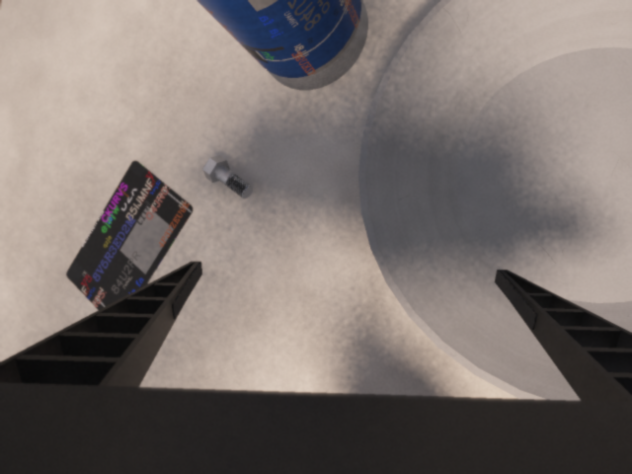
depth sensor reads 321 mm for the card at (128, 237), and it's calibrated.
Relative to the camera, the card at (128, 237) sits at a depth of 321 mm.
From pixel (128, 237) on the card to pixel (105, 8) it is 194 mm.
